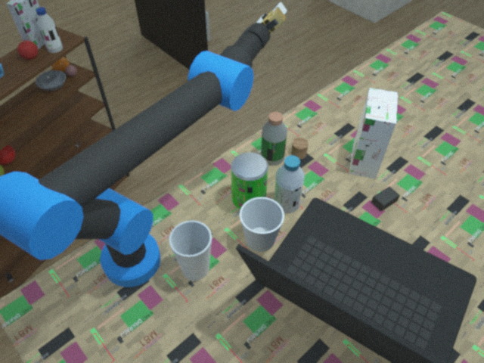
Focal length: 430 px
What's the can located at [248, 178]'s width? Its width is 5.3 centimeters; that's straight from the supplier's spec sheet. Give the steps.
True size = 5.3 cm, as given
Answer: 5.3 cm
